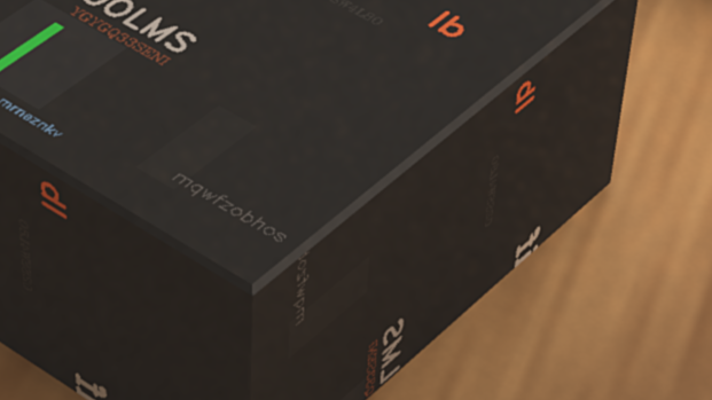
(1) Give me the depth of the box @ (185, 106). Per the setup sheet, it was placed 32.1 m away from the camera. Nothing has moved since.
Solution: It looks closer to 32.1 centimeters, so I'd double-check that 32.1 m.
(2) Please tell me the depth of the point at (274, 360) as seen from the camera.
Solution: Roughly 30.9 centimeters
